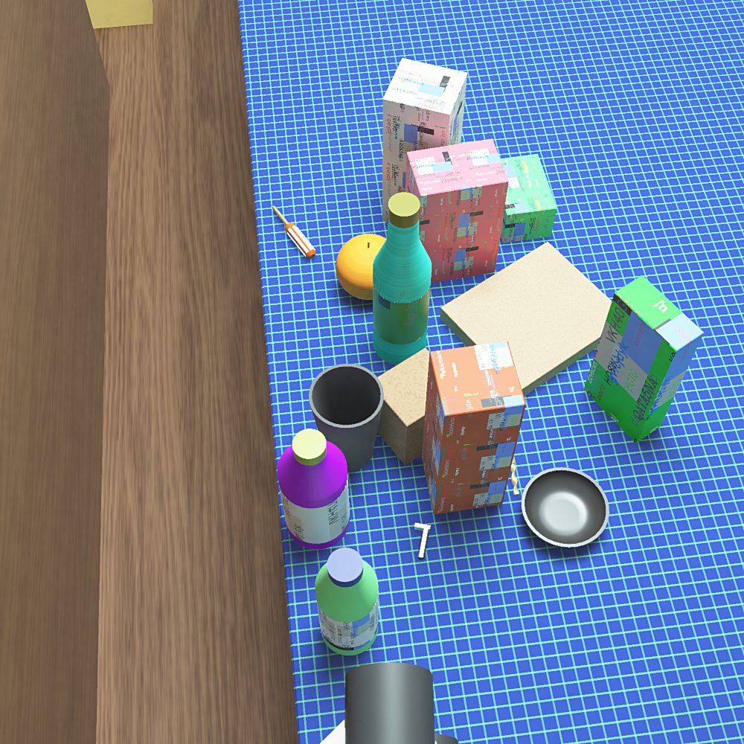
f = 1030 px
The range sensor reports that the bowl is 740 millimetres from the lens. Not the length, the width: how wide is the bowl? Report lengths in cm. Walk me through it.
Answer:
Depth ≈ 74.0 cm (from the question)
Edge pixels: (534, 476), (595, 538)
Apparent size = √((595 − 534)² + (538 − 476)²) = 87 px
Actual size = depth × apparent size ÷ focal length = 74.0 × 87 ÷ 1030 = 6.3 cm
